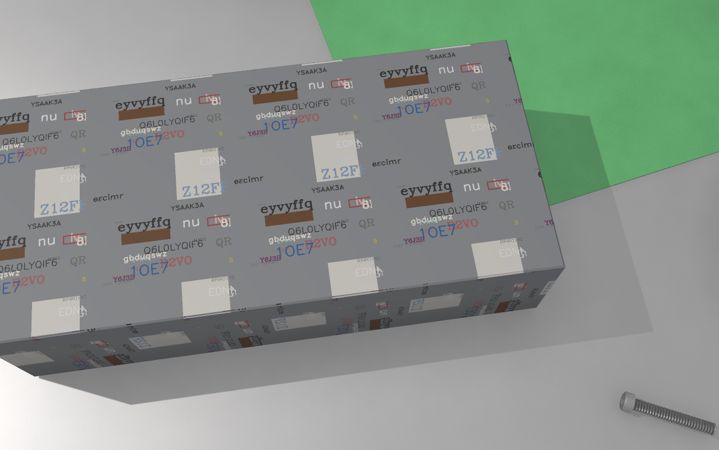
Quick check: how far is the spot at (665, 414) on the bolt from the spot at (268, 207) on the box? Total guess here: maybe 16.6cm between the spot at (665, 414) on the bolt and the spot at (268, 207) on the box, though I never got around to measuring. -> about 20.8cm
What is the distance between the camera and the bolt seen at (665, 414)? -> about 36.2cm
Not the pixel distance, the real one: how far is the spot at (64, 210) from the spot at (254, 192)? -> about 8.4cm
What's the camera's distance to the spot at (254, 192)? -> about 34.6cm
